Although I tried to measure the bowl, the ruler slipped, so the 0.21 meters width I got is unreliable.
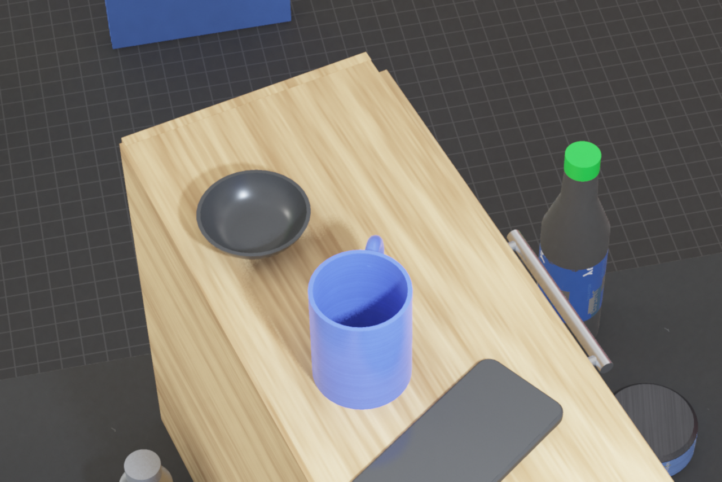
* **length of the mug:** 0.11 meters
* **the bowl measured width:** 0.08 meters
